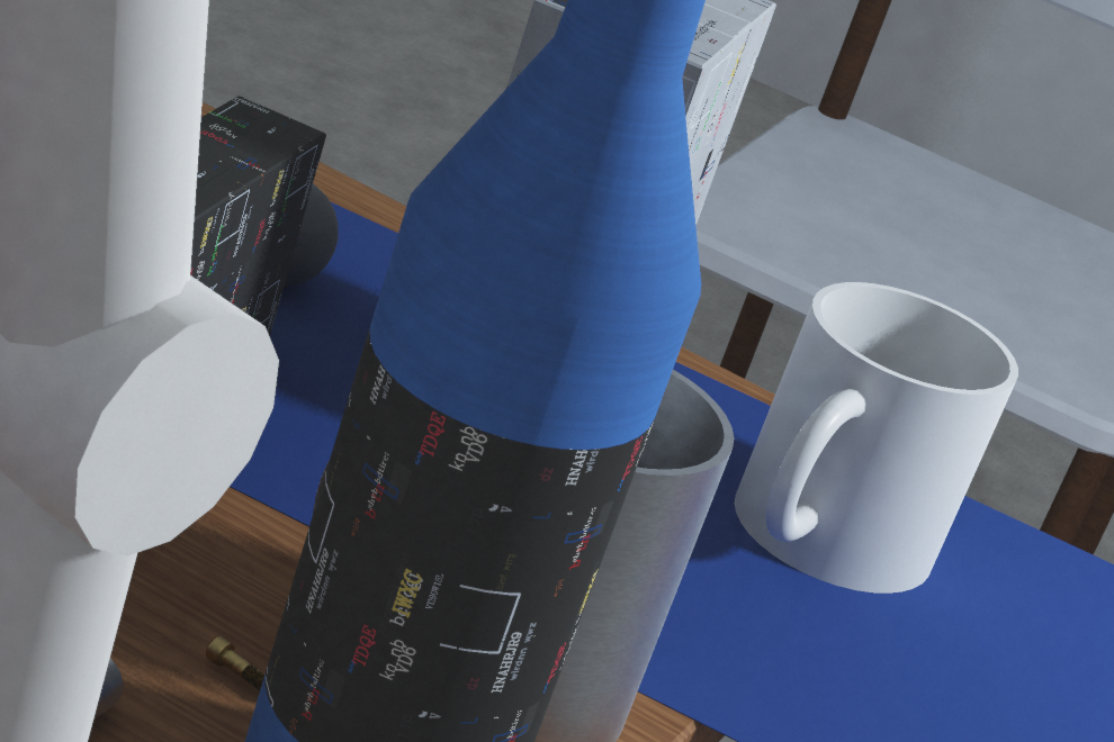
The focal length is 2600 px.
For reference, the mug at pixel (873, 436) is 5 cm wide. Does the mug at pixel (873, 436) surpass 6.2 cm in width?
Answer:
no
